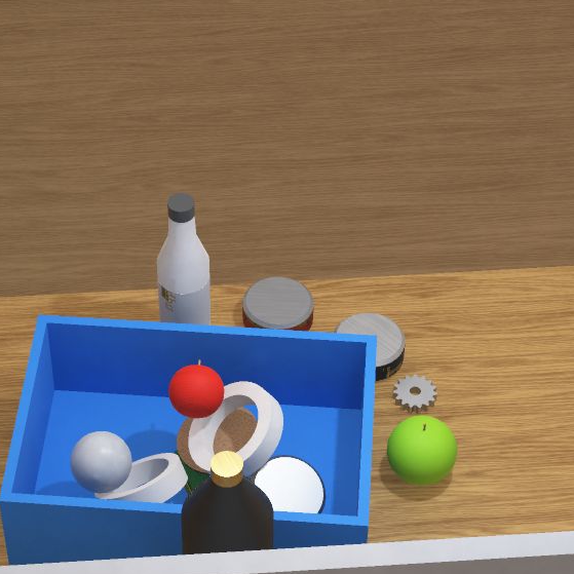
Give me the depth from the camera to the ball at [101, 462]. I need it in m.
1.95 meters
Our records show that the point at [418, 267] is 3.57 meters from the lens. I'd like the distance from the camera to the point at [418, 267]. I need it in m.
3.57 meters
